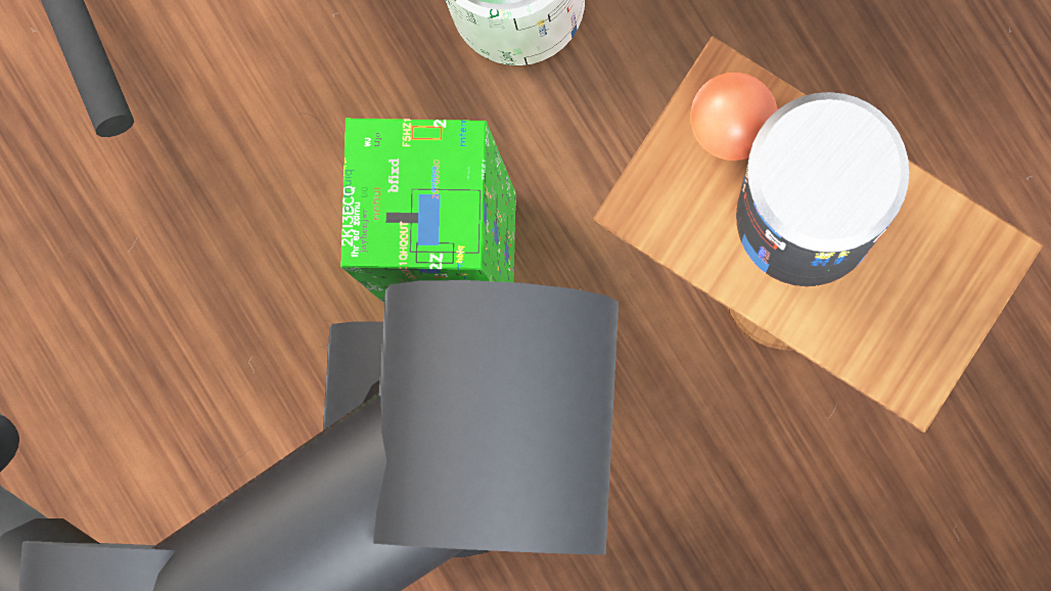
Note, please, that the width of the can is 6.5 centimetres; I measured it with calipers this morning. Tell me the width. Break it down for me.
True span = 6.5 cm (given)
No estimate is needed, so the answer is 6.5 cm.
